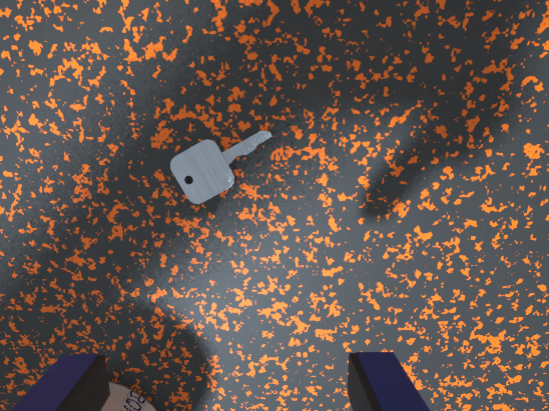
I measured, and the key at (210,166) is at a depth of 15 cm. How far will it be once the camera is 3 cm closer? 12 cm.
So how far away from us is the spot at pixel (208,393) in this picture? Roughly 17.8 cm.
